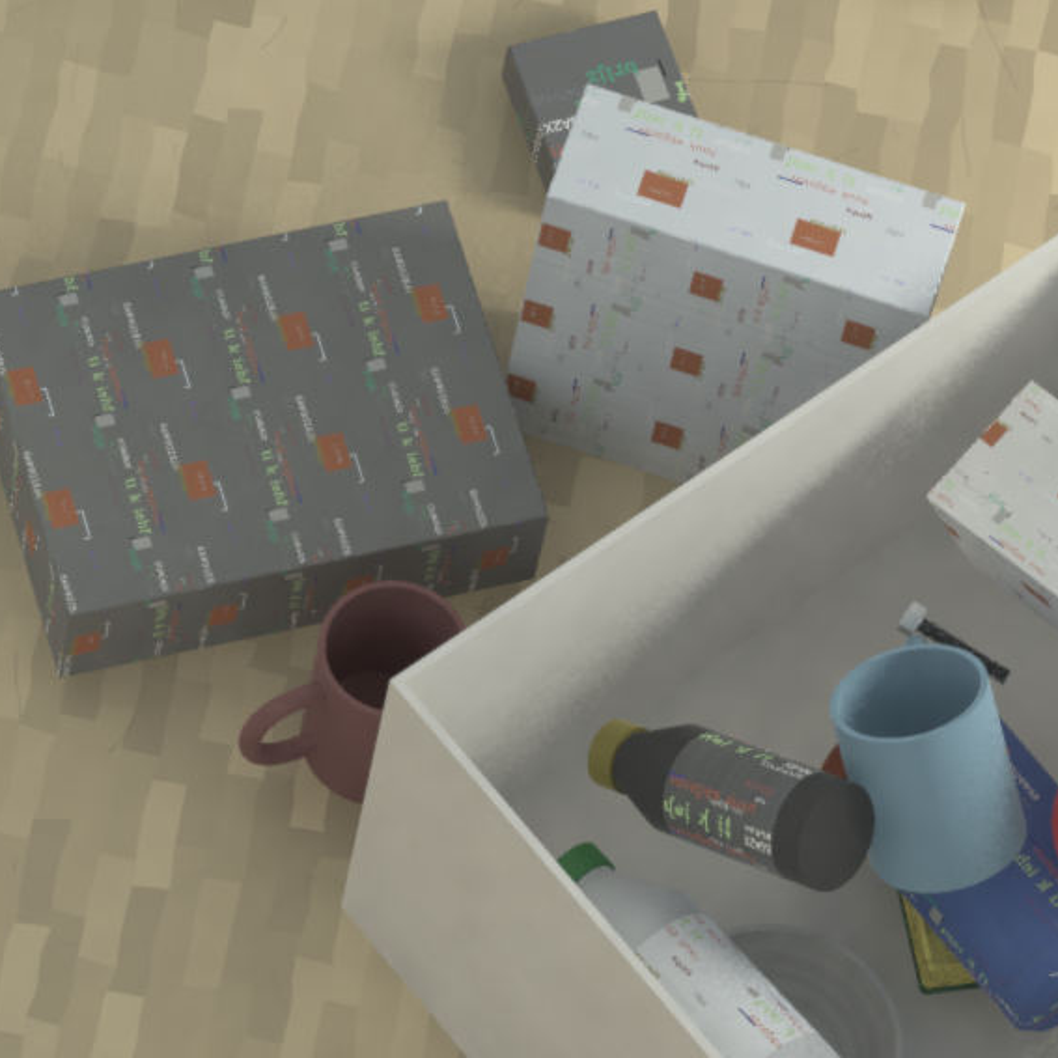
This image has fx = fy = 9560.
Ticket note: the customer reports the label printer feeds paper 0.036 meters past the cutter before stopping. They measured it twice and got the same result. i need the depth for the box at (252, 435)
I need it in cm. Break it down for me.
True size ≈ 22.5 cm
Edges: (4, 489), (505, 384)
Size in pixels = √((505 - 4)² + (489 - 384)²) = 512 px
Depth = focal length × true size / size in pixels = 9560 × 22.5 / 512 = 420.1 cm
